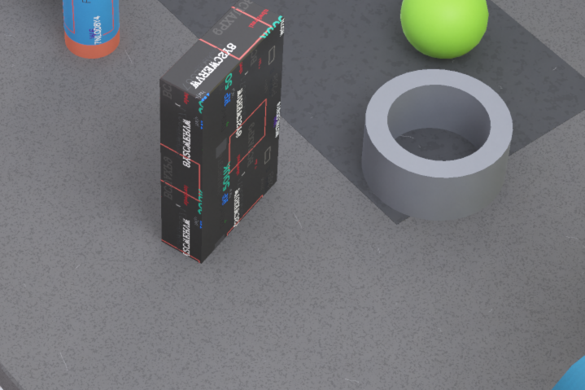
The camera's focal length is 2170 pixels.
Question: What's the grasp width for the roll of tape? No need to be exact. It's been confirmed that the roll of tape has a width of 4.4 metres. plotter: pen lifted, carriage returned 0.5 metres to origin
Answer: About 0.1 metres, going by the photo. Is 4.4 metres a typo?

